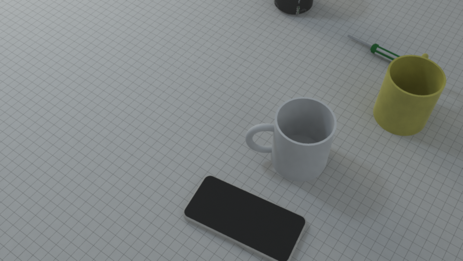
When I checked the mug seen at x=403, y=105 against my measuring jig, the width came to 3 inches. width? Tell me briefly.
The mug seen at x=403, y=105 has a width of 3 inches.
